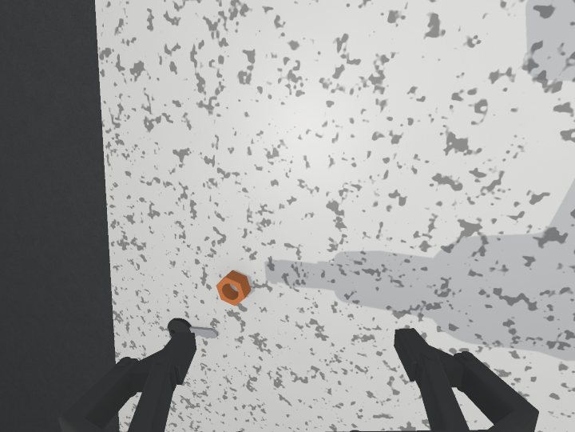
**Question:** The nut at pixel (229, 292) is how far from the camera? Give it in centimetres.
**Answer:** Seen from the camera, the nut at pixel (229, 292) lies at a depth of 22 cm.

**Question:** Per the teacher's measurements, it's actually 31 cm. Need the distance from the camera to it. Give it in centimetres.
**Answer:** In camera coordinates, the nut at pixel (229, 292) has a depth of 31 cm.

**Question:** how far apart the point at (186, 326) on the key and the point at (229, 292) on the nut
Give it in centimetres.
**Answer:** Measured in 3D, the distance from the point at (186, 326) on the key to the point at (229, 292) on the nut is 8 cm.

